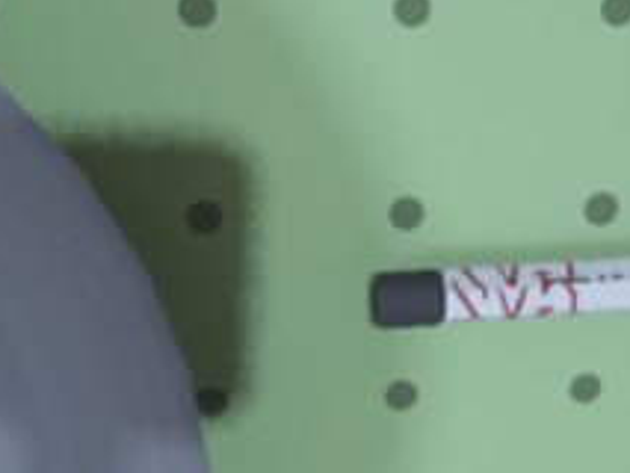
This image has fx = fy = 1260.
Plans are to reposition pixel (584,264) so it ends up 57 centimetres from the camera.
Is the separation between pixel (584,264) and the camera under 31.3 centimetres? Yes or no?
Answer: yes
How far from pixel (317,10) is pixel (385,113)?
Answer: 1.8 centimetres
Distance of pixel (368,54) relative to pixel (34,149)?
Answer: That's roughly 5.2 centimetres.
